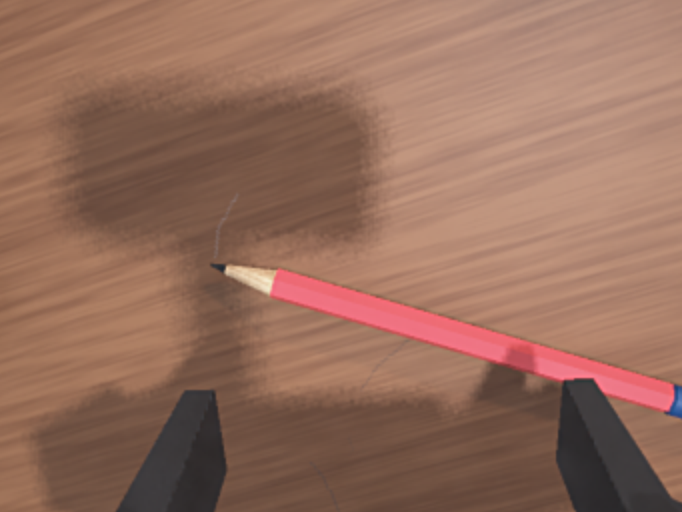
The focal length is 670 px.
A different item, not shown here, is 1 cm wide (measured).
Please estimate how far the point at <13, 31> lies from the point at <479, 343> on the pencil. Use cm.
roughly 14.8 cm

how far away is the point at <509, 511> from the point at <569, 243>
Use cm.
Roughly 8.3 cm in a straight line.

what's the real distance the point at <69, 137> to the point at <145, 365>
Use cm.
About 6.7 cm apart.

